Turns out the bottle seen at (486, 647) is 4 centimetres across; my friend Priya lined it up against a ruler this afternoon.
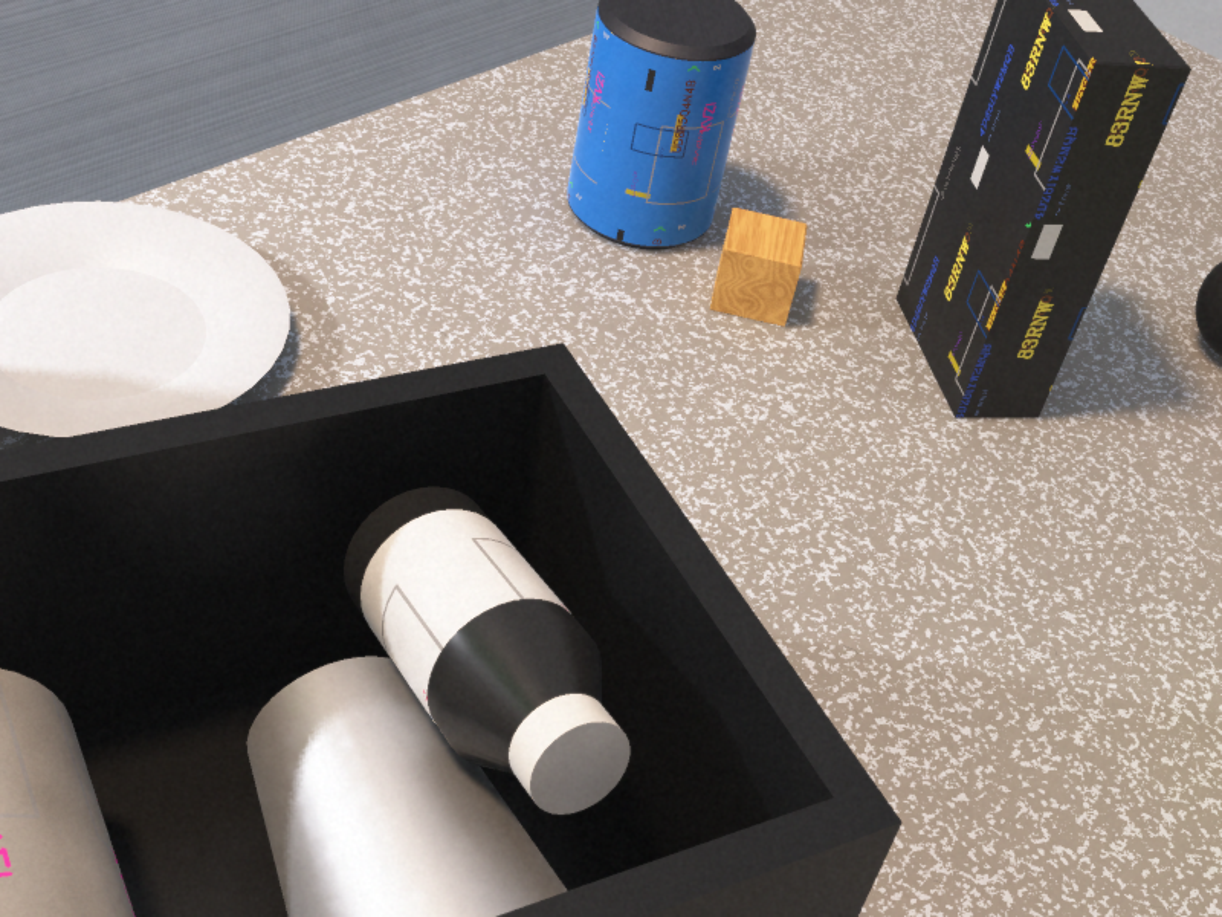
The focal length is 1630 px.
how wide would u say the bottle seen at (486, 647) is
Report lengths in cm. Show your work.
Real size ≈ 4.0 cm (your figure)
There's nothing to calculate: the width is 4.0 cm.
